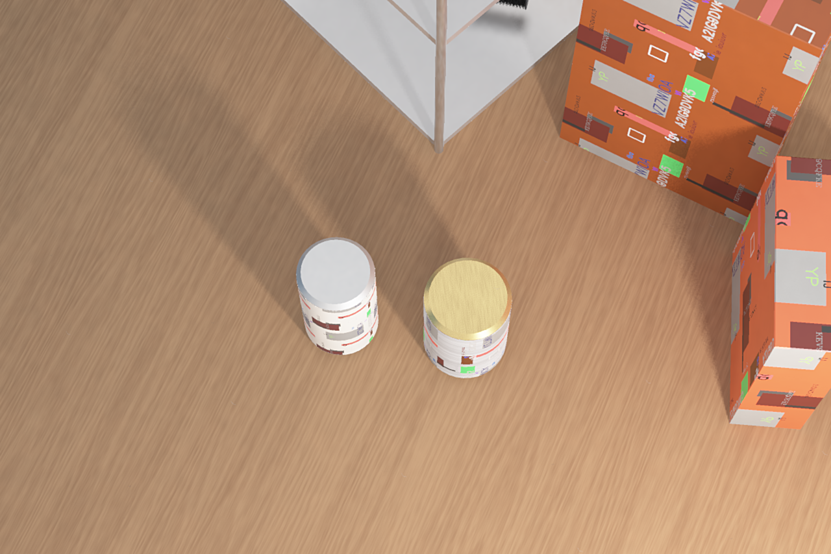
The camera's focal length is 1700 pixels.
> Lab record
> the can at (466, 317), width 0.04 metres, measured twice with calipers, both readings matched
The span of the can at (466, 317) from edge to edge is 0.04 metres.
